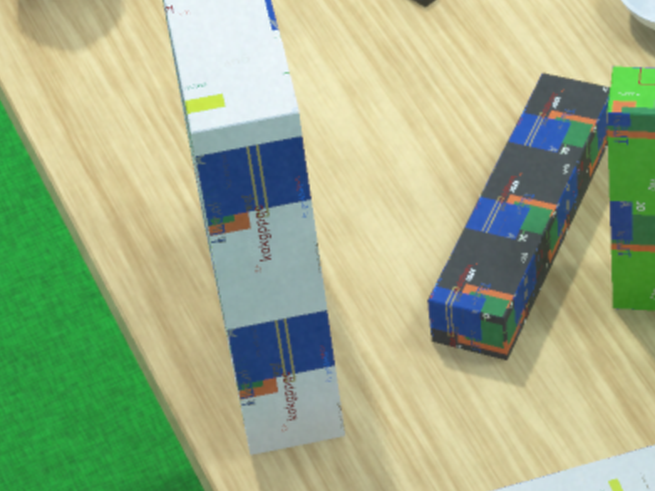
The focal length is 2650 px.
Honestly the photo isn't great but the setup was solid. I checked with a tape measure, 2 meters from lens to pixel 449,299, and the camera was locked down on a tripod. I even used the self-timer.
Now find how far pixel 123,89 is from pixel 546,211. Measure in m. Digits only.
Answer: 0.42
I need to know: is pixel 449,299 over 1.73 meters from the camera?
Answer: Yes
